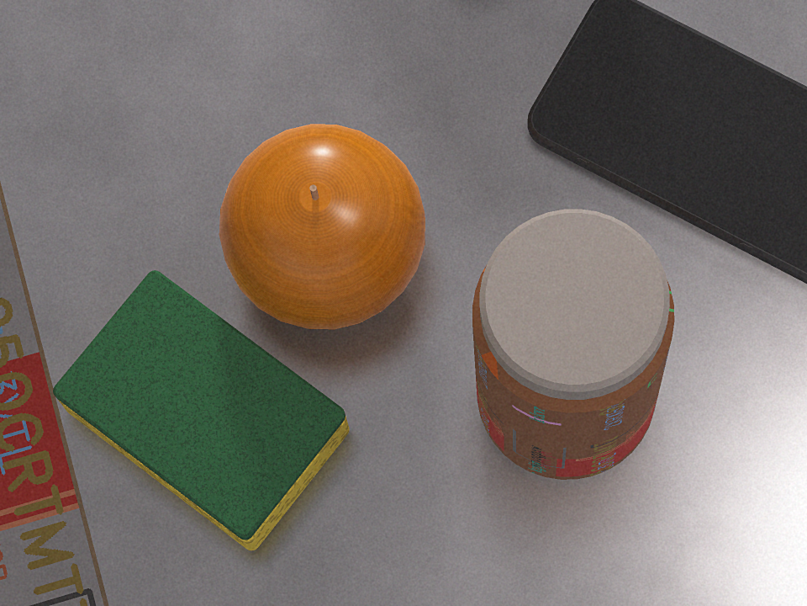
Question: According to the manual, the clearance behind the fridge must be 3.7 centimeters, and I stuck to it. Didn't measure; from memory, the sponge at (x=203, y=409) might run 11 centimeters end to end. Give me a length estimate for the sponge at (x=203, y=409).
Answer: 9.7 centimeters

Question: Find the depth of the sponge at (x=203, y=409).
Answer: 89.7 centimeters

